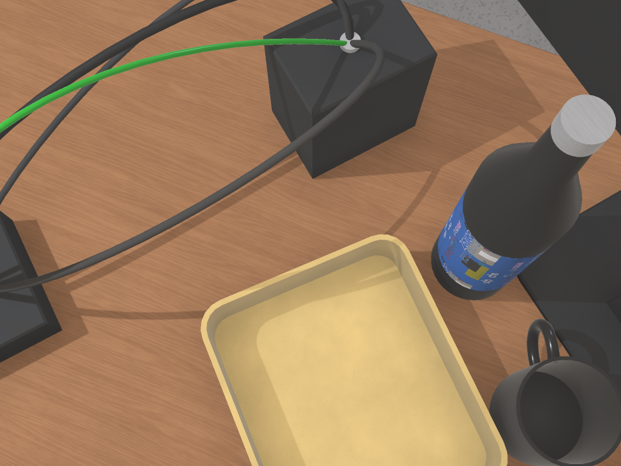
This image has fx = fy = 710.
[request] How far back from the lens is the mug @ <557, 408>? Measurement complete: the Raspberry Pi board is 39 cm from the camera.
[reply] ~63.3 cm
